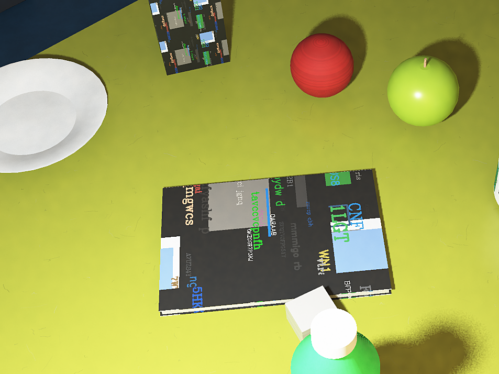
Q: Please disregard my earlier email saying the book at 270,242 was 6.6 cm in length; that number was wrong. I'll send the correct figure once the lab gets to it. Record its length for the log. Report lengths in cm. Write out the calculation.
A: Distance ≈ 80.5 cm
Edge pixels: (161, 252), (382, 231)
Span in pixels = sqrt((382 - 161)^2 + (252 - 231)^2) = 222 px
Focal length ≈ 880 px
Real span = distance * span in pixels / focal length = 80.5 * 222 / 880 = 20.3 cm
